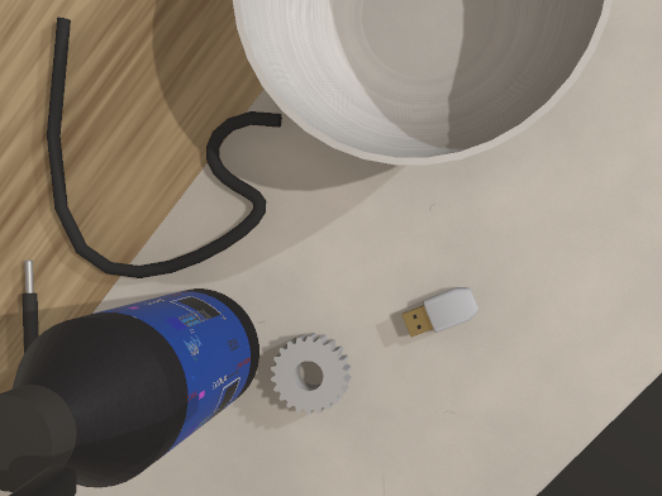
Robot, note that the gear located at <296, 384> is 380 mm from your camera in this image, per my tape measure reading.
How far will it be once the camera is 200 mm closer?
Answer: 180 mm
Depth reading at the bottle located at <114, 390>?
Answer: 265 mm
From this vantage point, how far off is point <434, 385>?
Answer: 378 mm
